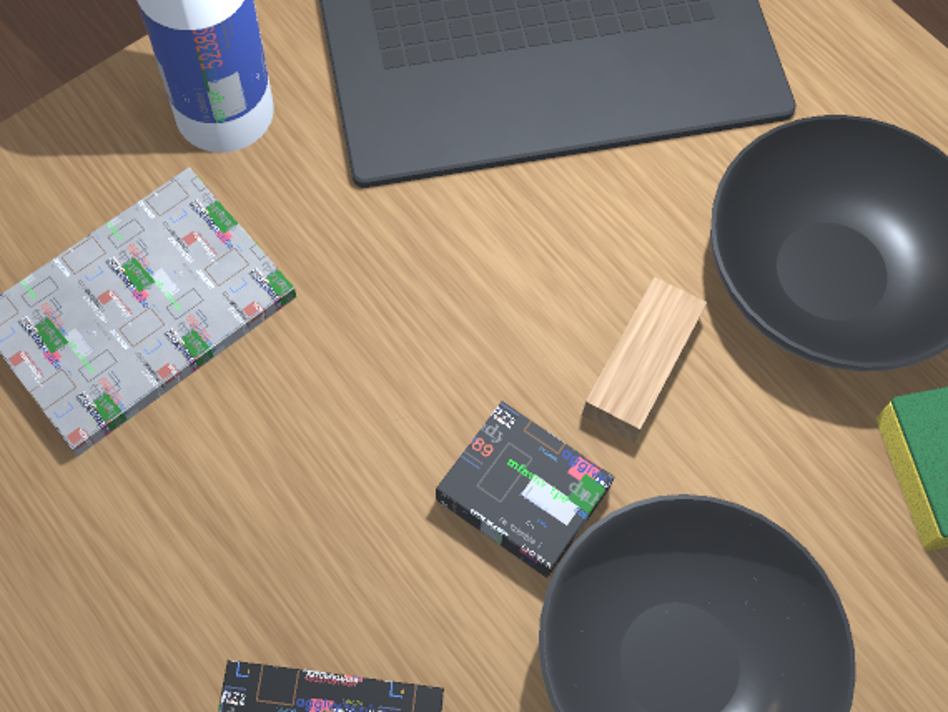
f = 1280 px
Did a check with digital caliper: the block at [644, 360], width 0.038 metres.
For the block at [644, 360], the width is 0.038 metres.
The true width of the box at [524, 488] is 0.088 metres.
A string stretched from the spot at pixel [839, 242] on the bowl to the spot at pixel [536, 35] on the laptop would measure 0.272 metres.
